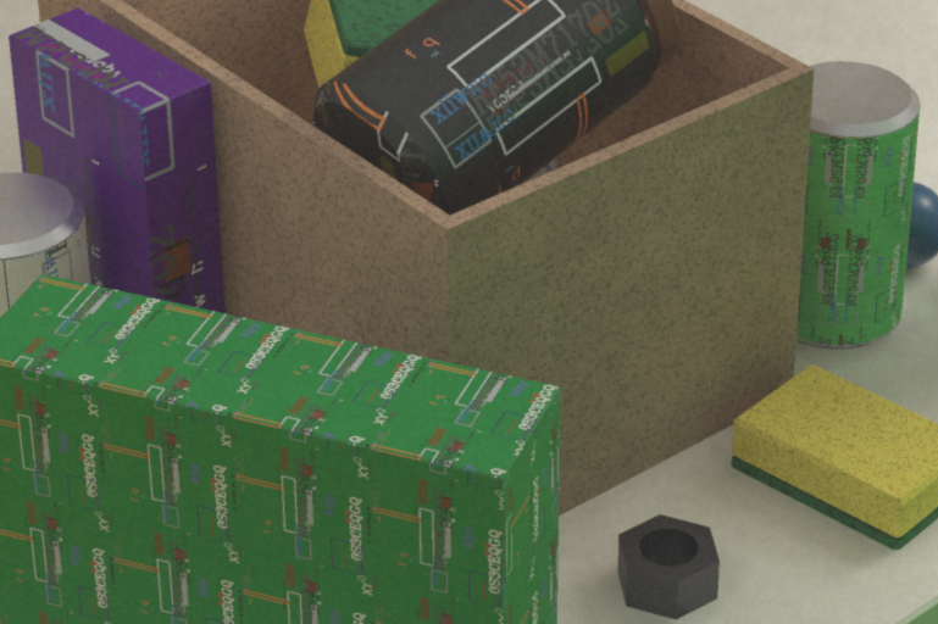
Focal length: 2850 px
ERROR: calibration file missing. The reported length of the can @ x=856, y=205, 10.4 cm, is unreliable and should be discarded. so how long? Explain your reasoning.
Distance ≈ 131.8 cm
Edges: (851, 348), (866, 63)
Apparent span = √((866 - 851)² + (348 - 63)²) = 285 px
True span = distance × apparent span / focal length = 131.8 × 285 / 2850 = 13.2 cm
